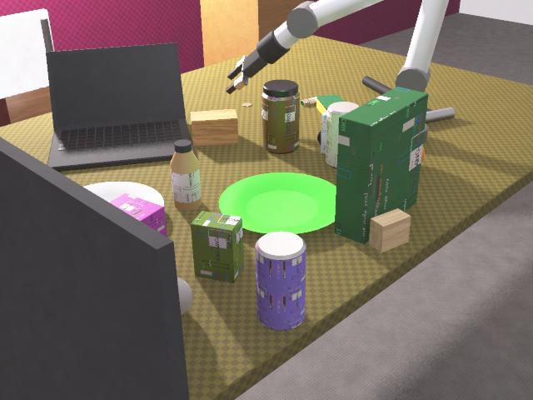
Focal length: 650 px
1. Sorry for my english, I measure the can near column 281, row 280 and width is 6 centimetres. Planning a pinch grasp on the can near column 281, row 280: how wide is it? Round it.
6 centimetres
